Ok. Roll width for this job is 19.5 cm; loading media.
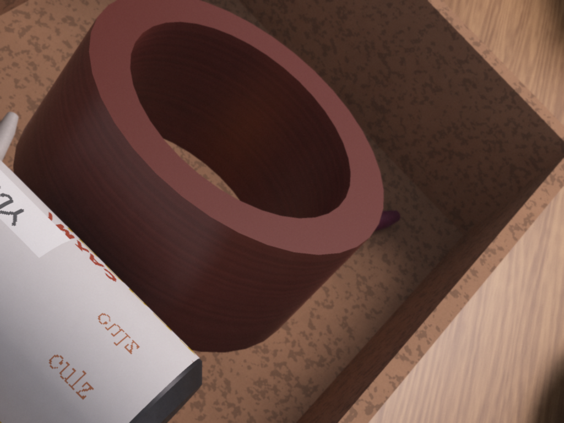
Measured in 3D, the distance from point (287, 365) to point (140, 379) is 15.8 cm.
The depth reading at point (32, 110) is 41.8 cm.
